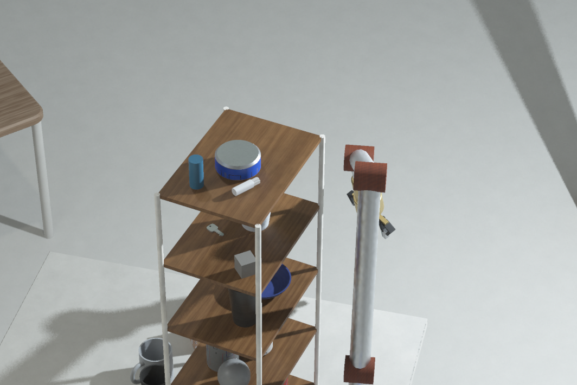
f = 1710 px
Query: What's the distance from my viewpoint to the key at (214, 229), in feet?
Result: Somewhere near 10.8 ft.
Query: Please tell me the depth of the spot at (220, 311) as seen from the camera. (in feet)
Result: Roughly 11 ft.
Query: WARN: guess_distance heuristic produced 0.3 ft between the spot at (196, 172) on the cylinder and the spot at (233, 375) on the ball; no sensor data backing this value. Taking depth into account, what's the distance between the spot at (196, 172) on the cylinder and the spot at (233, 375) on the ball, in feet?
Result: About 1.6 ft.
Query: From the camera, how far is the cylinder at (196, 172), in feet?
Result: Somewhere near 10.1 ft.
